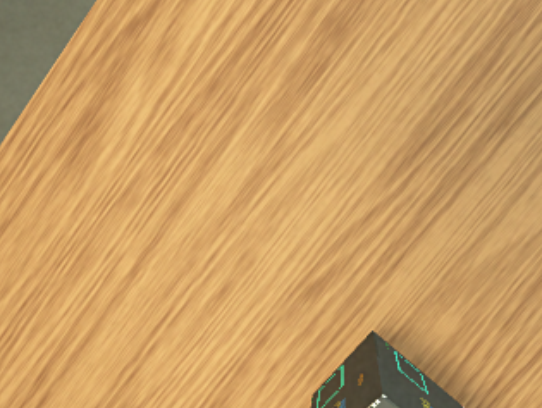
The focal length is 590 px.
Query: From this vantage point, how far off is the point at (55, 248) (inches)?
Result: About 11.7 in from the camera.
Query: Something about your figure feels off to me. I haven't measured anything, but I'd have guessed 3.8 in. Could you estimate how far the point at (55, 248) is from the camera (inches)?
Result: Somewhere near 11.7 in.
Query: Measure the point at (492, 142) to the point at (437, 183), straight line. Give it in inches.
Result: approx 1.2 in
